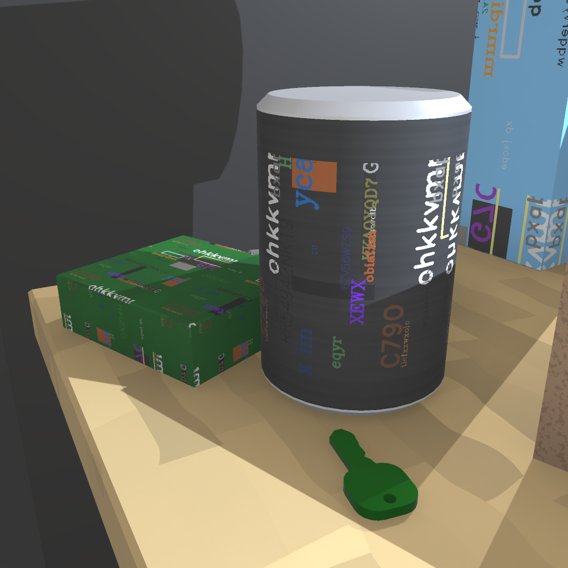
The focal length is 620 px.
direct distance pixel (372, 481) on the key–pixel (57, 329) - 0.175 meters.
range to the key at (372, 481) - 0.187 meters.
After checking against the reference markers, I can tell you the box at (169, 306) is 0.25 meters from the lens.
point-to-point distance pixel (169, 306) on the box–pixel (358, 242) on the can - 0.09 meters.
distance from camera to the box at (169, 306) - 0.25 meters.
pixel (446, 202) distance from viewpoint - 0.203 meters.
